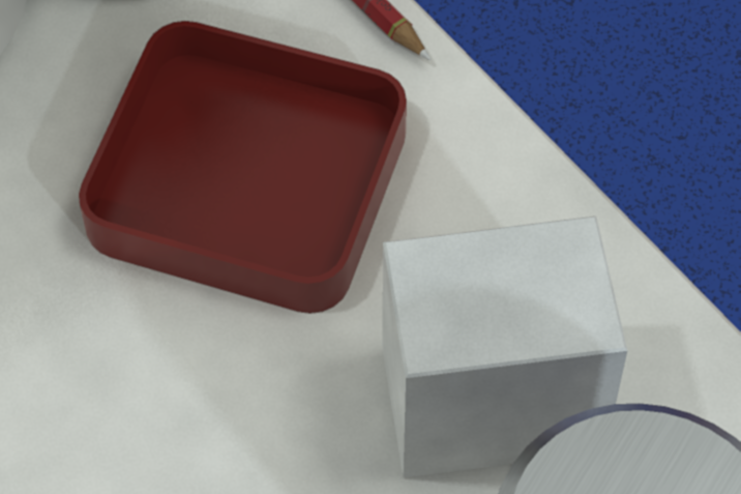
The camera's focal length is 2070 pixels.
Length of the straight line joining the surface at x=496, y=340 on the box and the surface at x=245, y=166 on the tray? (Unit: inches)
5.6 inches.

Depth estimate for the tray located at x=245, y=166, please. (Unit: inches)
27.2 inches.

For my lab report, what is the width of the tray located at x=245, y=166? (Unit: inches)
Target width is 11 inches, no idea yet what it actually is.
3.7 inches.

